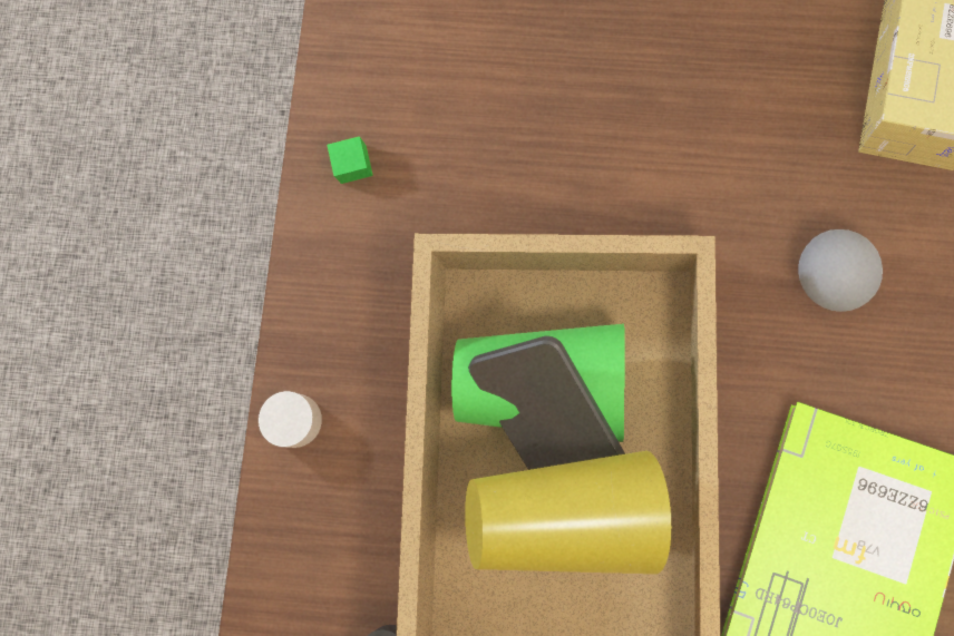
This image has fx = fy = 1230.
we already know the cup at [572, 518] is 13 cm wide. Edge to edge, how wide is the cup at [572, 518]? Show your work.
Physical size ≈ 13.0 cm (as stated)
Answer: 13.0 cm
